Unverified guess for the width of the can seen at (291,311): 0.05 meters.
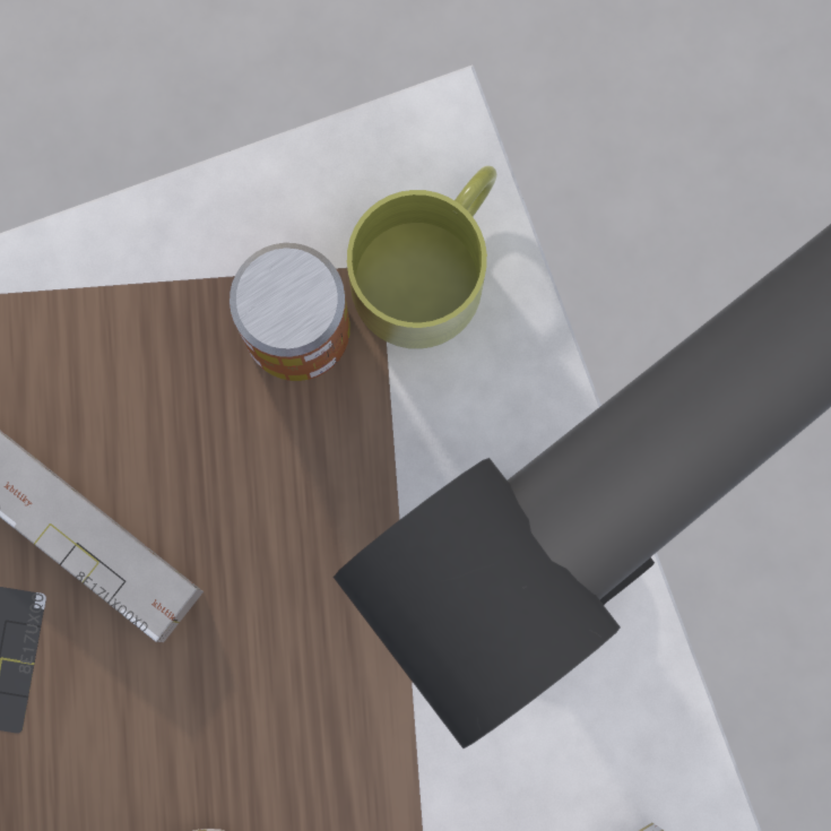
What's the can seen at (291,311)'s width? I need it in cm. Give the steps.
Depth ≈ 131.4 cm
Edge pixels: (242, 336), (342, 286)
Size in pixels = √((342 - 242)² + (336 - 286)²) = 112 px
Focal length ≈ 2310 px
Physical size = depth · size in pixels / focal length = 131.4 · 112 / 2310 = 6.4 cm
